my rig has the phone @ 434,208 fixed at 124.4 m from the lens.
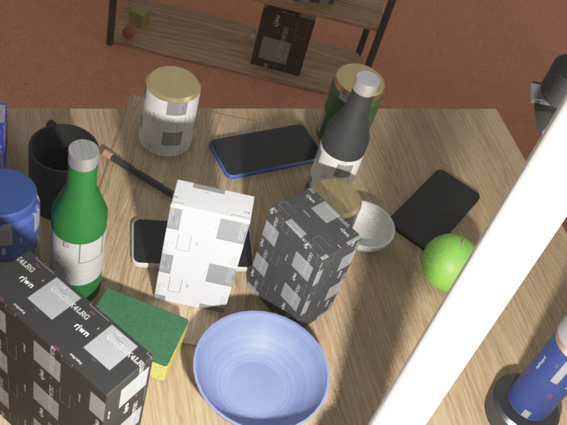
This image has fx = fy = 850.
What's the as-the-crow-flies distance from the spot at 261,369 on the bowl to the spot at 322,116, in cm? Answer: 43.3 centimeters
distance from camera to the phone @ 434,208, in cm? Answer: About 124.4 centimeters, going by the photo. Is 124.4 m a typo?
